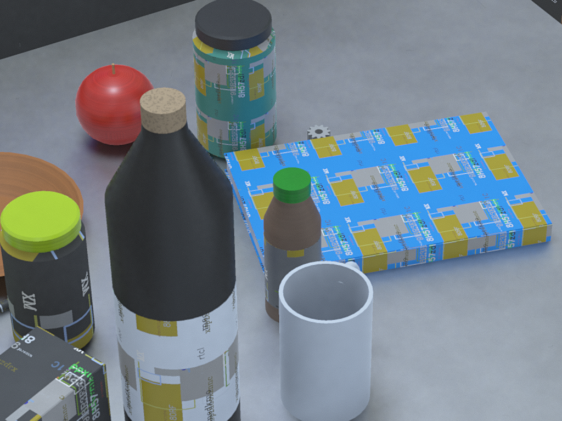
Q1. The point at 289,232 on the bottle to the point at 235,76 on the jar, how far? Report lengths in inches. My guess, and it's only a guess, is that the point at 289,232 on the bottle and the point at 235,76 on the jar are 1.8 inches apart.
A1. 8.7 inches

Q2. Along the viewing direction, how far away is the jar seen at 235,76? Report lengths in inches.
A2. 61.8 inches

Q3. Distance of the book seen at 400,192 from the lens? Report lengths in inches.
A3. 61.6 inches

